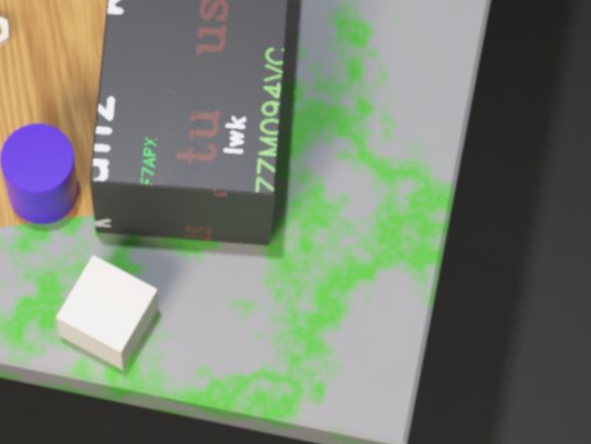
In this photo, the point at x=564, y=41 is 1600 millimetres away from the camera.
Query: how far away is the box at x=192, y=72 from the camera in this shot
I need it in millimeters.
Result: 876
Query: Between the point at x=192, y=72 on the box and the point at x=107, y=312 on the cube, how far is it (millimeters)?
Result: 95
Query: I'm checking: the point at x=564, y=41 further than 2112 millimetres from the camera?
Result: No.
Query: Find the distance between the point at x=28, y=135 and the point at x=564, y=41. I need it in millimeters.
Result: 768
